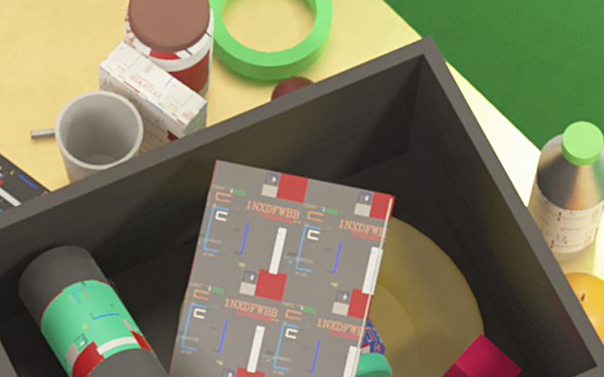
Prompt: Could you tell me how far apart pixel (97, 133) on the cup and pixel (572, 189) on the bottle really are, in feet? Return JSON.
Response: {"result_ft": 1.2}

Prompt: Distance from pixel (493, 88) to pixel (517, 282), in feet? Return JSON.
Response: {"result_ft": 2.9}

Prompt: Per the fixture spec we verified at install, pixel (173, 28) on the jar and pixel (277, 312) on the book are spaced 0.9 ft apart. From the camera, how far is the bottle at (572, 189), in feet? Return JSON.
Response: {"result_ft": 9}

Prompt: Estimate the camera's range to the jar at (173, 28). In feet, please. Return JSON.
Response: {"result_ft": 9.2}

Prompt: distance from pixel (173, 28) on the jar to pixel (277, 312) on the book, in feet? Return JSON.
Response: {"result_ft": 0.9}

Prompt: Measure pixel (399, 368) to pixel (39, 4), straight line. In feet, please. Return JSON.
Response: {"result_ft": 1.4}

